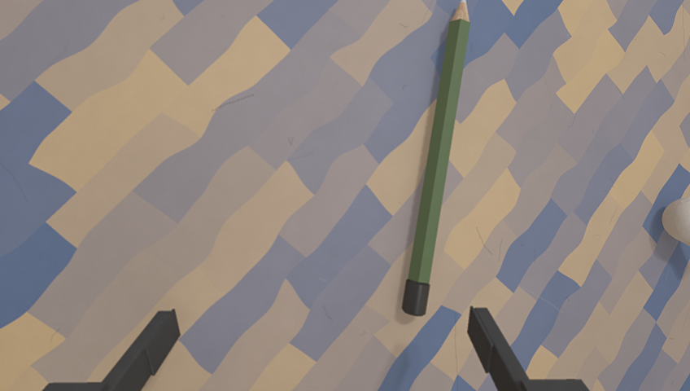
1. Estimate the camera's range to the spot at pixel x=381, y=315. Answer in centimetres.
14.4 cm
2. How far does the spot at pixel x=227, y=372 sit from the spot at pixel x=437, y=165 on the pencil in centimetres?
11.3 cm
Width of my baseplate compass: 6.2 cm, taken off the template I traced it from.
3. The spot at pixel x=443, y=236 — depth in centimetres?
15.3 cm
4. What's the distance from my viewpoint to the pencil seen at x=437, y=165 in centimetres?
14.1 cm
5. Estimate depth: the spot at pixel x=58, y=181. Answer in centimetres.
11 cm
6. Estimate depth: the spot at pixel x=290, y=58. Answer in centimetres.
13.3 cm
